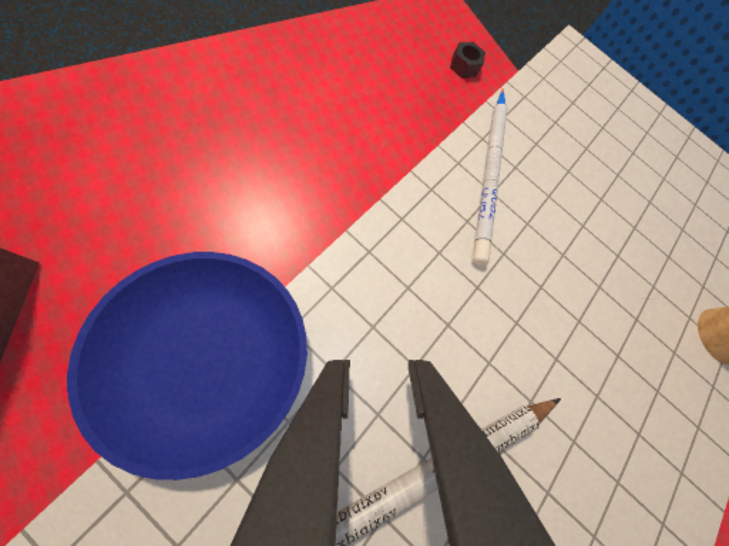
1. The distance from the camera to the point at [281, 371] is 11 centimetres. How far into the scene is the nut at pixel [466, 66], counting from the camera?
17.2 centimetres
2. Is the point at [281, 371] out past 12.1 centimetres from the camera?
no
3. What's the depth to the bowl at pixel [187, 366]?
10.8 centimetres
